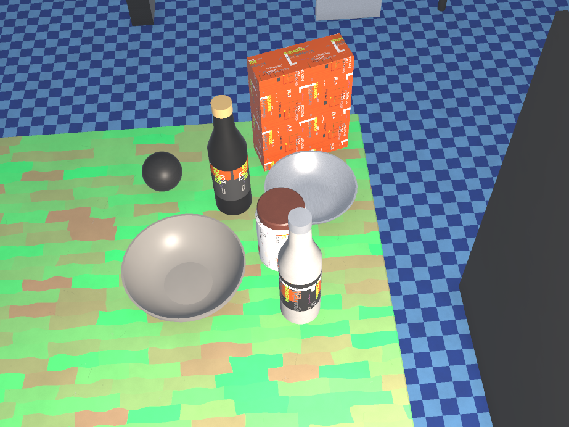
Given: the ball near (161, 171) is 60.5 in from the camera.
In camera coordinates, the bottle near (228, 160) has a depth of 55.6 in.
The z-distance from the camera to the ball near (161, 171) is 60.5 in.
